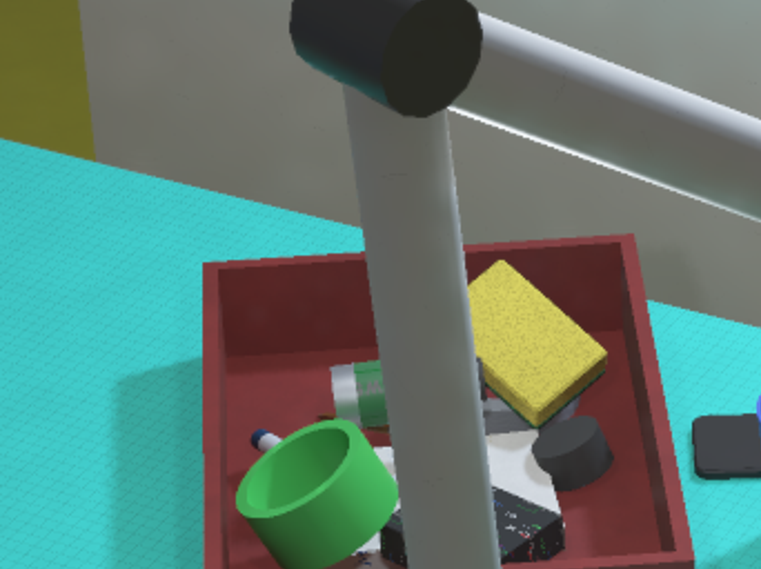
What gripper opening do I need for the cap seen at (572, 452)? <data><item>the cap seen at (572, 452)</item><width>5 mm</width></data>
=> I think there's been a mix-up: it looks like 5 centimetres, not 5 mm.
